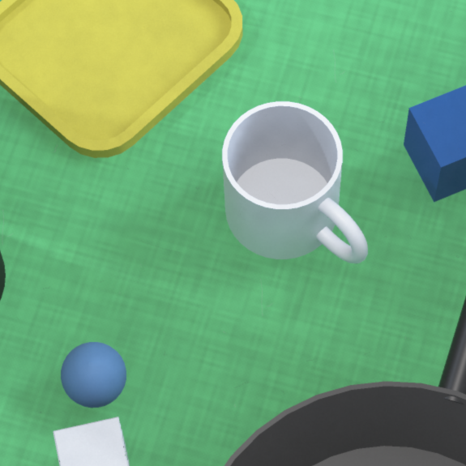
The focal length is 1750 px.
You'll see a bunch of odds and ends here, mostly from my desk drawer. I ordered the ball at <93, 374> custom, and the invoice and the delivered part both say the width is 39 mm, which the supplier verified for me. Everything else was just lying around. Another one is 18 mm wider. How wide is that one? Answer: It works out to 57 mm.
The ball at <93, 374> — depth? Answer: That's 1046 mm.
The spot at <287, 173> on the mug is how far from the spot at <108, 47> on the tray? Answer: 153 mm
